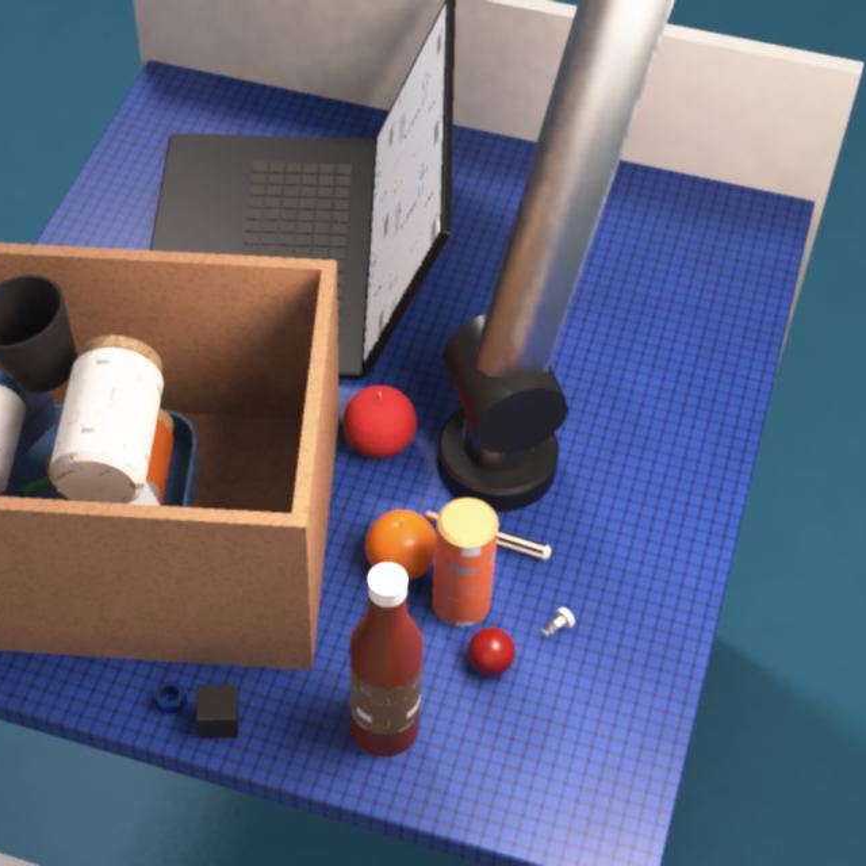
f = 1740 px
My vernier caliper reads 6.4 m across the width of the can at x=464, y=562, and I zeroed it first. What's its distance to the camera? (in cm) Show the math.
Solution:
6.4 m can't be right, so I'll go by the picture.
True size ≈ 5.1 cm
Edge pixels: (434, 560), (492, 563)
Size in the image = √((492 - 434)² + (563 - 560)²) = 58 px
Depth = focal length × true size / size in the image = 1740 × 5.1 / 58 = 153.0 cm
